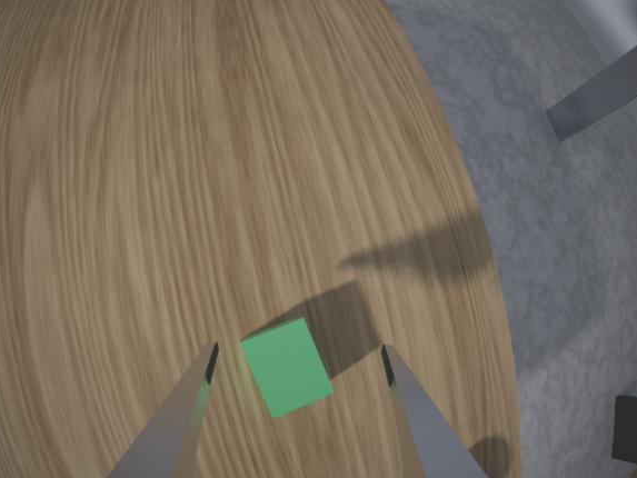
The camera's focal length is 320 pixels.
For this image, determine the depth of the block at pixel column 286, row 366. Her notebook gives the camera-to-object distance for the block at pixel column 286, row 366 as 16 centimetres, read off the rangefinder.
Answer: 16 centimetres
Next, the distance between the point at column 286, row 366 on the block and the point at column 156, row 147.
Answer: 16 centimetres
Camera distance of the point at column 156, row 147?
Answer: 19.1 centimetres
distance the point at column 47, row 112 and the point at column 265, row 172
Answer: 18.7 centimetres
